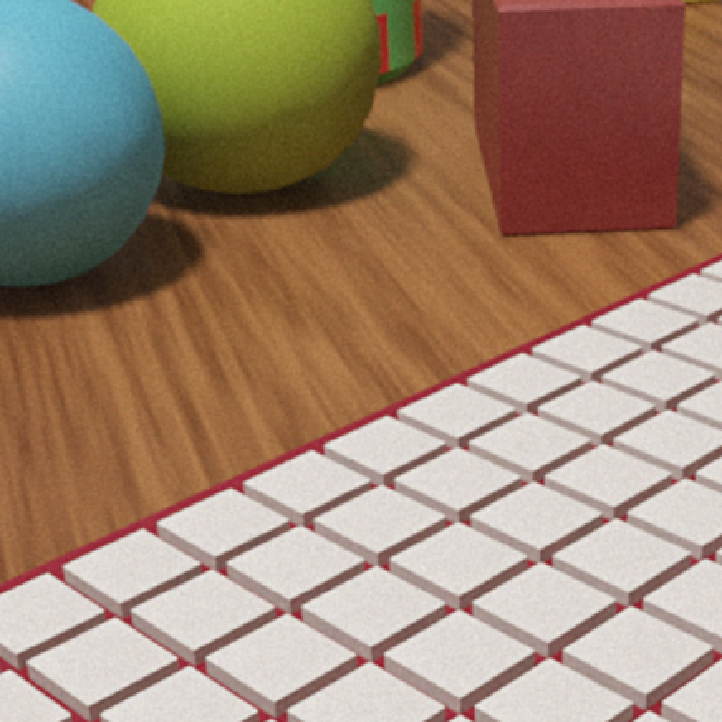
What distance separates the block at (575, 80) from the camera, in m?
0.432 m
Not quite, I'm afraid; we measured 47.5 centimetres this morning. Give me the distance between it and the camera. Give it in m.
0.475 m
